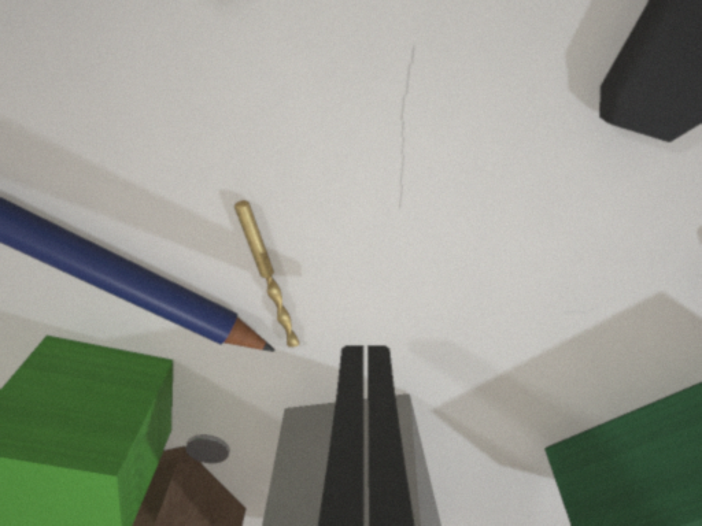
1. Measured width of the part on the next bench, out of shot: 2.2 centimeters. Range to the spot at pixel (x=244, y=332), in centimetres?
14.1 centimeters
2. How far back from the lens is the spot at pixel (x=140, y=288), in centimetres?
12.9 centimeters
